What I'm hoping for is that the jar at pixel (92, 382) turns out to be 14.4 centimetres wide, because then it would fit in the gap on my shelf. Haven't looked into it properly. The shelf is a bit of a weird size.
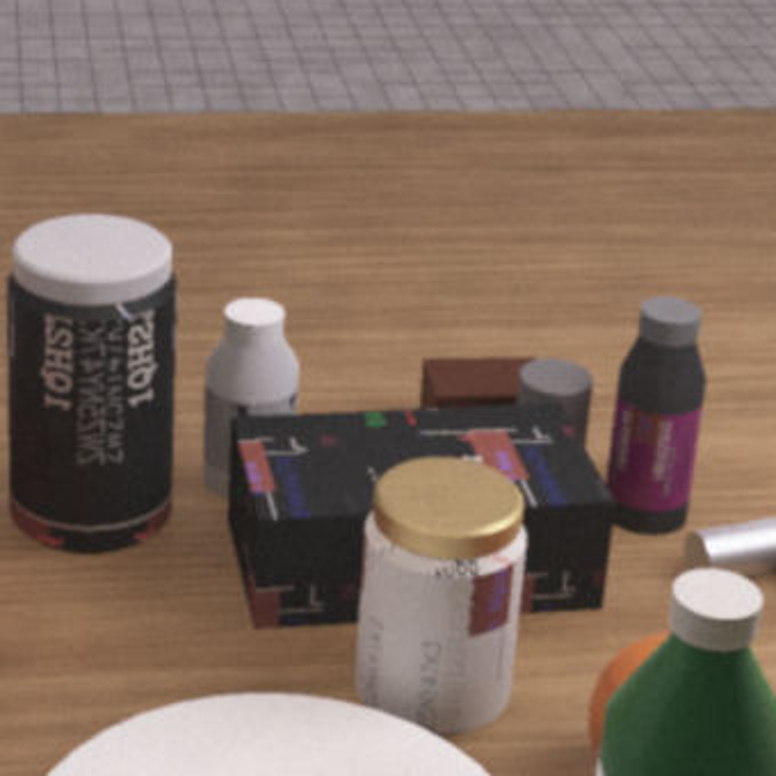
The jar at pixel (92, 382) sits 101.8 centimetres from the camera.
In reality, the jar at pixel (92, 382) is 8 centimetres wide.
